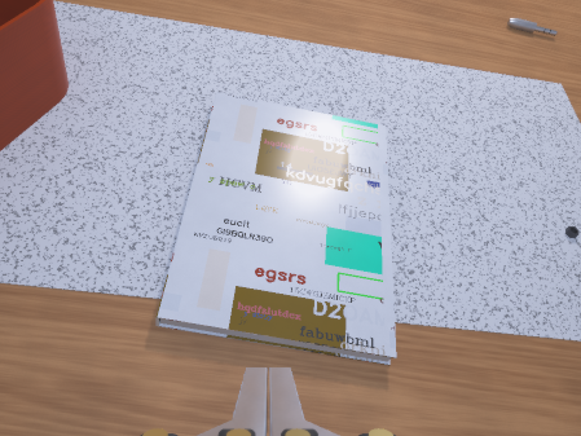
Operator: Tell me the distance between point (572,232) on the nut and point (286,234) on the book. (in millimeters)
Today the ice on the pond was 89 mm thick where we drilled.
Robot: 268
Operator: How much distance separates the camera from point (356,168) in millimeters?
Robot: 450
